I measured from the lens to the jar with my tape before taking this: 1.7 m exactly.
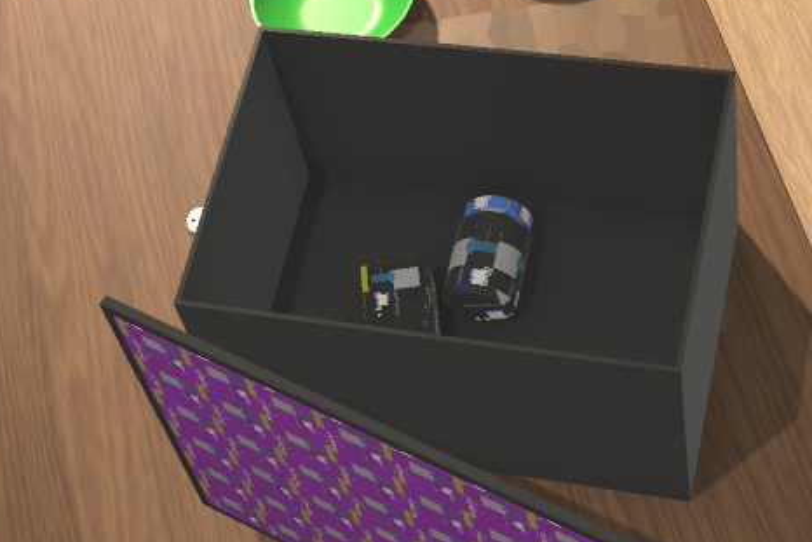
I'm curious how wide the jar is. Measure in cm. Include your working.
Depth = 170.0 cm (from the question)
Endpoints: (454, 251), (524, 267)
Apparent size = √((524 − 454)² + (267 − 251)²) = 72 px
Focal length ≈ 2190 px
Physical size = depth × apparent size / focal length = 170.0 × 72 / 2190 = 5.6 cm
